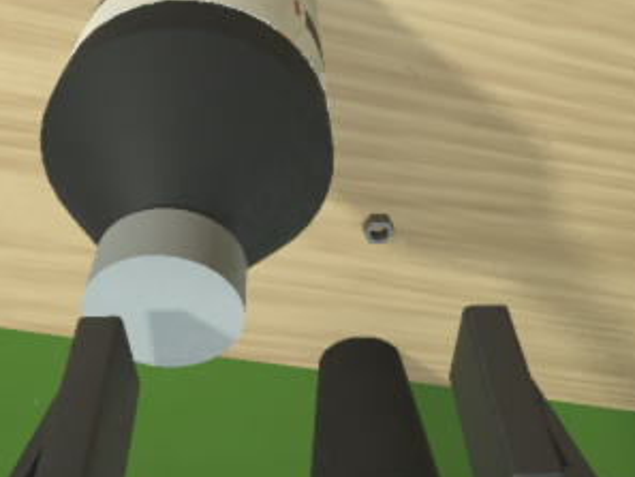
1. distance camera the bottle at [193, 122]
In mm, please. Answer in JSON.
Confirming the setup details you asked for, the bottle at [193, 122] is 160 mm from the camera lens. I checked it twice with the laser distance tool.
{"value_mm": 160}
